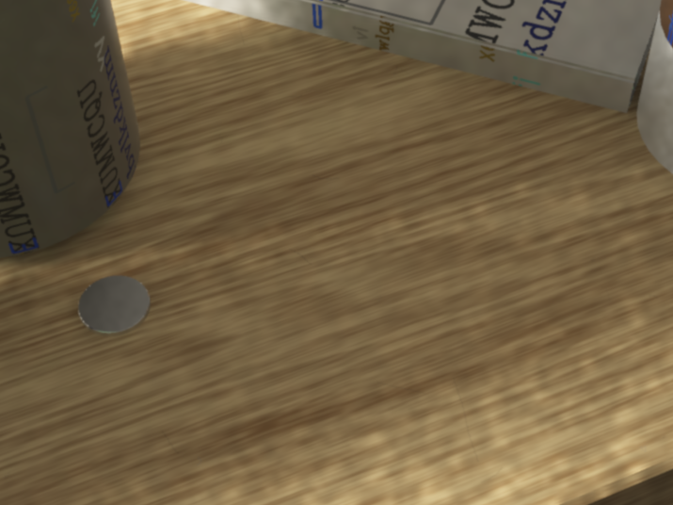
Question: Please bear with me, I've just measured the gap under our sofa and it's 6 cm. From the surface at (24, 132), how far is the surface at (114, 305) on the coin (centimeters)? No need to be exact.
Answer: 5

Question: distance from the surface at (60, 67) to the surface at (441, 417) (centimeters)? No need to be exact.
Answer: 13

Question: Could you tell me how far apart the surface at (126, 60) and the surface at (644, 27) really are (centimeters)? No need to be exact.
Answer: 16

